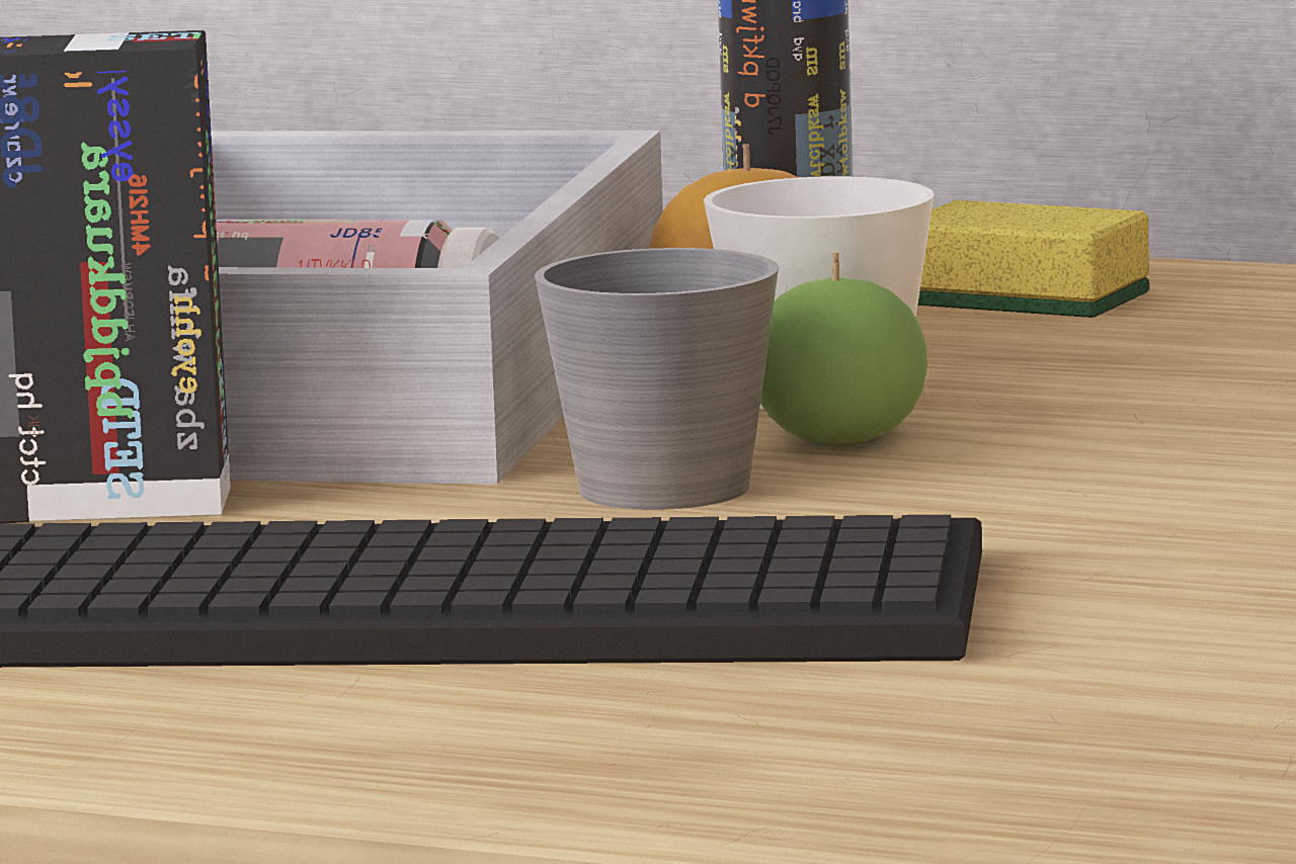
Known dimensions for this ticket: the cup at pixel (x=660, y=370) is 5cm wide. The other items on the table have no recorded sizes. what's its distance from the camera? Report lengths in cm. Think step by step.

Real size = 5.0 cm (as stated)
Opposite edges: (556, 378), (762, 378)
Size in pixels = 762 - 556 = 206 px
Focal length: about 5260 px
Depth = focal length * real size / size in pixels = 5260 * 5.0 / 206 = 127.7 cm
